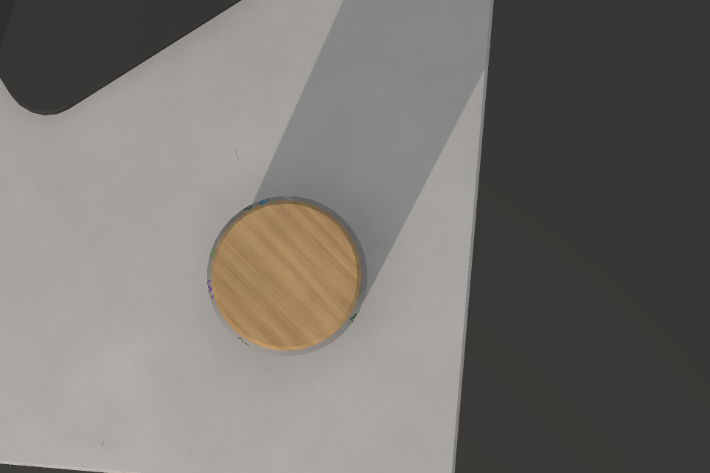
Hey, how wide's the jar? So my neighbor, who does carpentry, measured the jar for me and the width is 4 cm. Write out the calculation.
Real size = 4.0 cm, as given
So the width is 4.0 cm.
